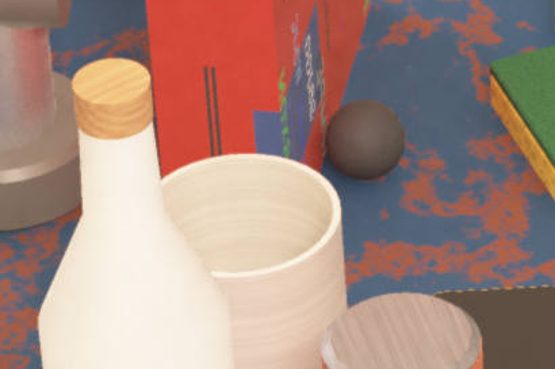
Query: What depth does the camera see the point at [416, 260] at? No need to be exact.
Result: 2.6 meters
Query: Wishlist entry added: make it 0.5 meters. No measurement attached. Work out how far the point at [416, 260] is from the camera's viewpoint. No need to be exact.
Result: 2.6 meters
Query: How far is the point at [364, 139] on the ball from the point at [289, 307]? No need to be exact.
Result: 0.2 meters
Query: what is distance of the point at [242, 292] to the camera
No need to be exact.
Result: 2.4 meters
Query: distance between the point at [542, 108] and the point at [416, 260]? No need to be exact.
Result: 0.1 meters
